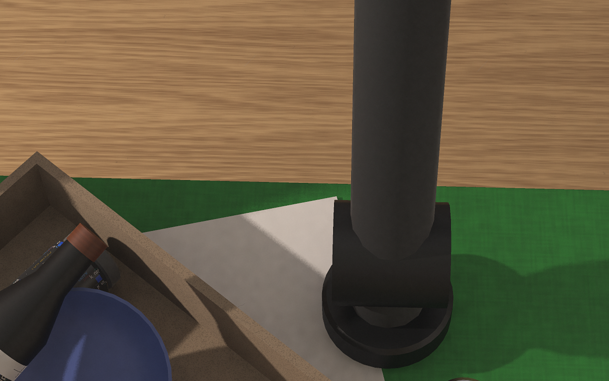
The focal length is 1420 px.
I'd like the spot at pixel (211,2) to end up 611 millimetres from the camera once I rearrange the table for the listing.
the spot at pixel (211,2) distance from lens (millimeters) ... 2270
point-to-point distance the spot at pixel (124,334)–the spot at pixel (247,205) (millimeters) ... 200
